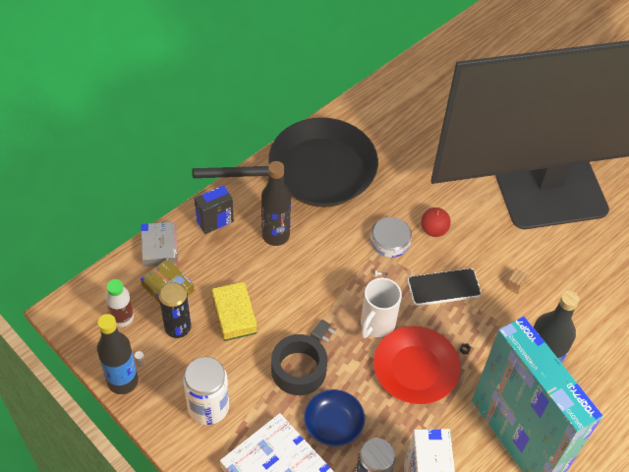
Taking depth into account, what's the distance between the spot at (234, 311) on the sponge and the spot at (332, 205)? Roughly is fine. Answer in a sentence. The distance from the spot at (234, 311) on the sponge to the spot at (332, 205) is 0.3m.
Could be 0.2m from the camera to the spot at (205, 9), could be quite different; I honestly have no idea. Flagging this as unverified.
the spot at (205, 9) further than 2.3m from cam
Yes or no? Yes
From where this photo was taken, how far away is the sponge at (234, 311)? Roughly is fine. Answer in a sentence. Relative to the camera, the sponge at (234, 311) sits at a depth of 2m.
